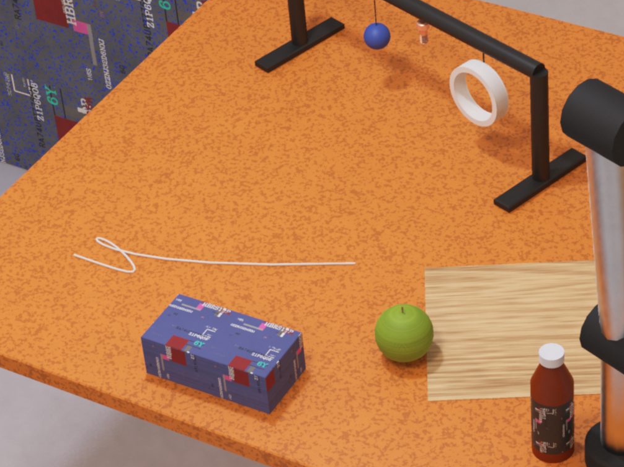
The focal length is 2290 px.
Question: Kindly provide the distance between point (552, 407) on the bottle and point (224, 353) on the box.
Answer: 43 cm

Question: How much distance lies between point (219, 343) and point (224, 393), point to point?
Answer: 6 cm

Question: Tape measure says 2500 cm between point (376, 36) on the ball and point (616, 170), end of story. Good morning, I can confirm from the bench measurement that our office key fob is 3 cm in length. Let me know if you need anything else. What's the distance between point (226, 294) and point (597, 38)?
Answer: 78 cm

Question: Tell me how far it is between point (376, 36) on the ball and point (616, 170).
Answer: I think there's been a mix-up: it looks like 94 cm, not 2500 cm.

